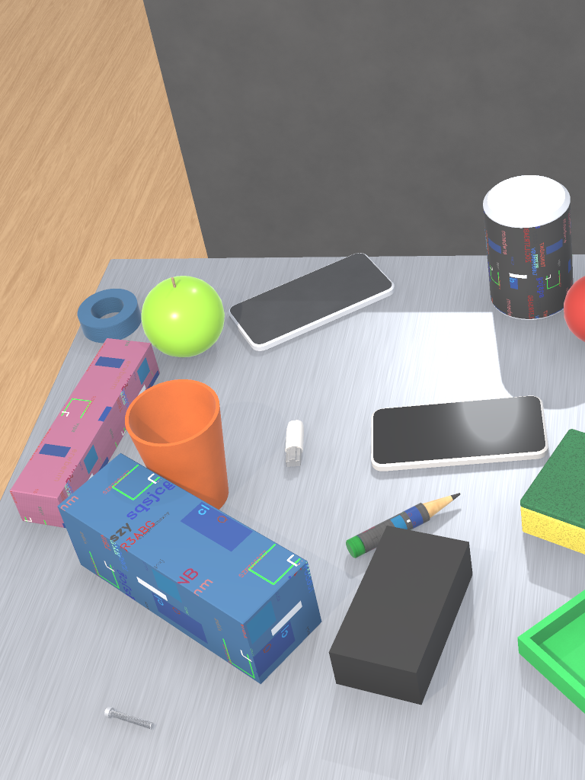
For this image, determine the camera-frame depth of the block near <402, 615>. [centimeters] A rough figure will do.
98 centimeters.

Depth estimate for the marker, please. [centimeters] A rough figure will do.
107 centimeters.

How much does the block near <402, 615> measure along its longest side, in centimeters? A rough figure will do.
13 centimeters.

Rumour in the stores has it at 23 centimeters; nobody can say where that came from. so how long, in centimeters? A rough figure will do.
13 centimeters.

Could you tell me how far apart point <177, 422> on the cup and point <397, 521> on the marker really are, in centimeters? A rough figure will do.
20 centimeters.

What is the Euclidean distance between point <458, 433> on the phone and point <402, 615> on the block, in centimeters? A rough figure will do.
21 centimeters.

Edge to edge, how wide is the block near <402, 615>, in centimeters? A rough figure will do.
7 centimeters.

